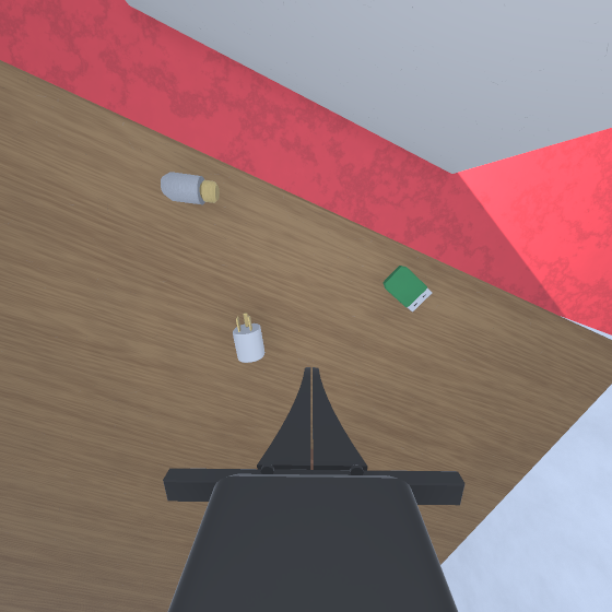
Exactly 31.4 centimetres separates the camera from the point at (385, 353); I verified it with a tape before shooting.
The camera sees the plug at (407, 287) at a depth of 27.8 centimetres.
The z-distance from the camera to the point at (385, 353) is 31.4 centimetres.
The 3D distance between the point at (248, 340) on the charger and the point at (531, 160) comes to 128.2 centimetres.
